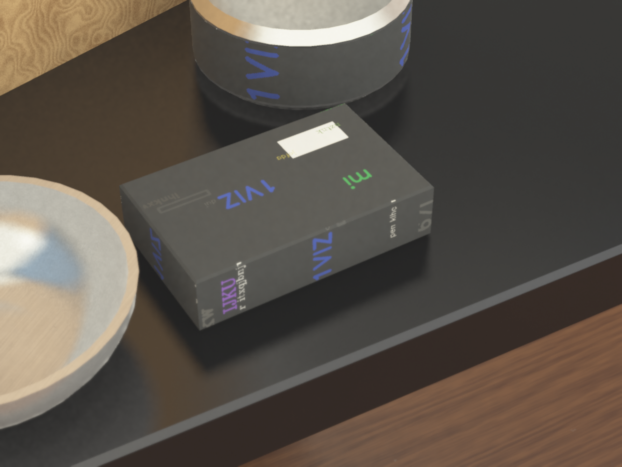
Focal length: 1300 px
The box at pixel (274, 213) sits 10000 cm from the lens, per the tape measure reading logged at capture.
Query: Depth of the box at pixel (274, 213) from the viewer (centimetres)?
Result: I think there's been a mix-up: it looks like 40.9 cm, not 10000 cm.
